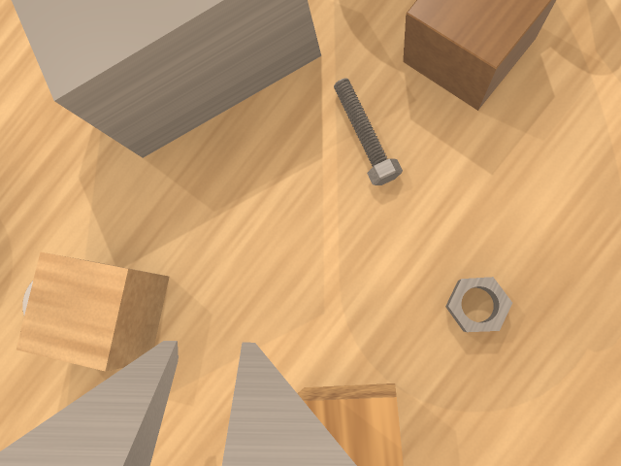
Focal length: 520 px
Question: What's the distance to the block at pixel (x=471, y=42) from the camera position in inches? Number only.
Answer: 5.9

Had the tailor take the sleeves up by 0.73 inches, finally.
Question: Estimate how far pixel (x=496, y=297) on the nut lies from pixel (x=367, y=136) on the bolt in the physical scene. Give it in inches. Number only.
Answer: 2.6

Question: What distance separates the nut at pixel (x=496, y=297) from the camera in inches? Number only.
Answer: 6.3

